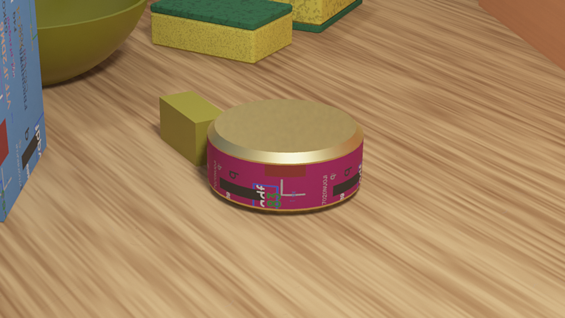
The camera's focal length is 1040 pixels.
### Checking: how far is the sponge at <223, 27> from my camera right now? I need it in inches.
29.8in or so.

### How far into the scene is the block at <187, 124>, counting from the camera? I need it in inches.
It's about 23.3in away.

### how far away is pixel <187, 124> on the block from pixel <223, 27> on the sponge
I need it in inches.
The distance is about 7.2in.

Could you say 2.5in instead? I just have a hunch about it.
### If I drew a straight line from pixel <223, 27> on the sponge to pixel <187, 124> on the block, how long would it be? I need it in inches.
Roughly 7.2in.

